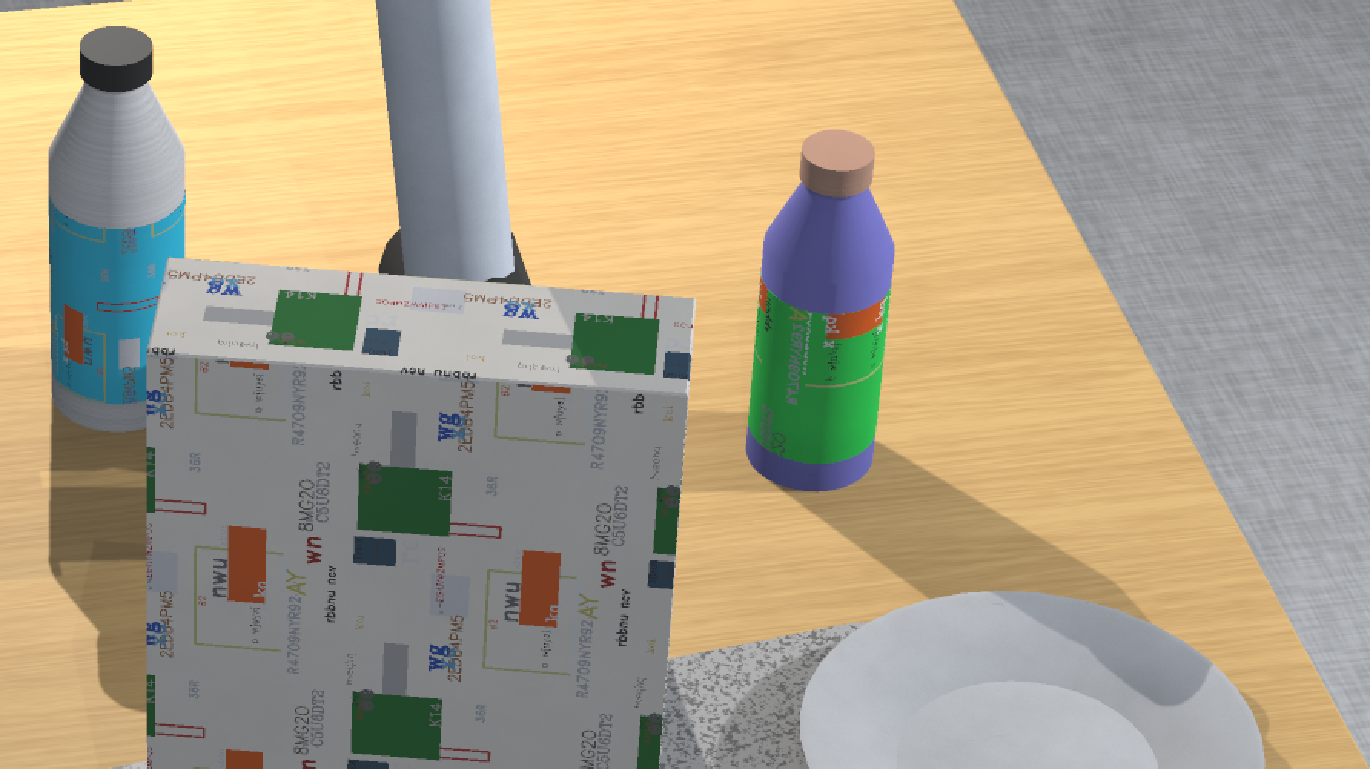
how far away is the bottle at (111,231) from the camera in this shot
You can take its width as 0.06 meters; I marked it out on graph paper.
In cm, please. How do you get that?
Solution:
Physical span ≈ 6.0 cm, as given
Edges: (49, 228), (185, 228)
Span in pixels = 185 - 49 = 136 px
Focal length ≈ 5250 px
Depth = focal length × physical span / span in pixels = 5250 × 6.0 / 136 = 231.6 cm
